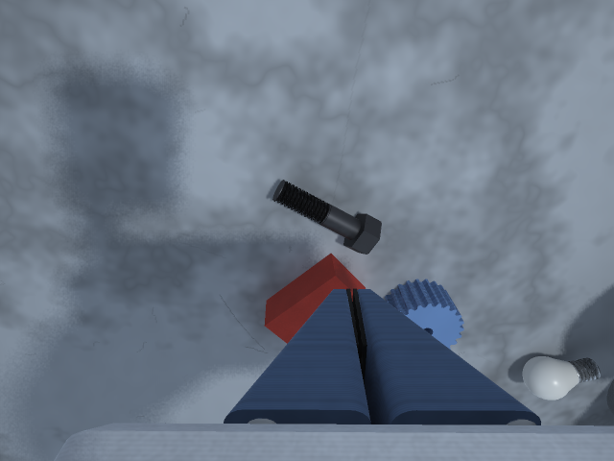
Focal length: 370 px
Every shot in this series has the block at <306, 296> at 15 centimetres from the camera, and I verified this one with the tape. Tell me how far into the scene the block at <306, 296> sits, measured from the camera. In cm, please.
15 centimetres
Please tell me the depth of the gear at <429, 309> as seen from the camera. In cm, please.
roughly 16 centimetres
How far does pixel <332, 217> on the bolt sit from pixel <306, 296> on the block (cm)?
roughly 3 centimetres
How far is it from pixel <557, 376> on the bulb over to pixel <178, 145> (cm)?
roughly 20 centimetres
